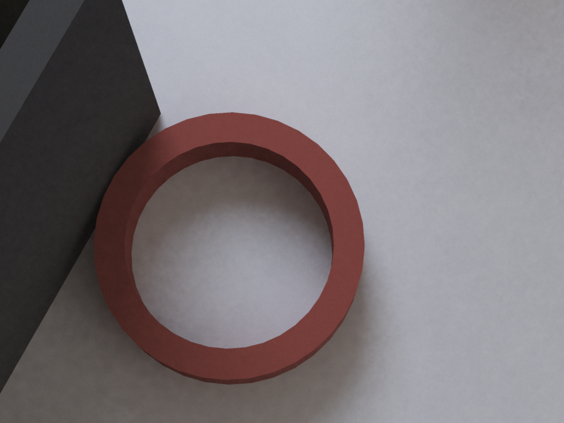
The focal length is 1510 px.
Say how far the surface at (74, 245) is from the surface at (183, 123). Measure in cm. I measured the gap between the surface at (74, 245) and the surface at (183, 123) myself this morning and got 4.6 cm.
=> 4.6 cm
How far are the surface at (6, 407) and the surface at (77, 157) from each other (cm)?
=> approx. 9.1 cm
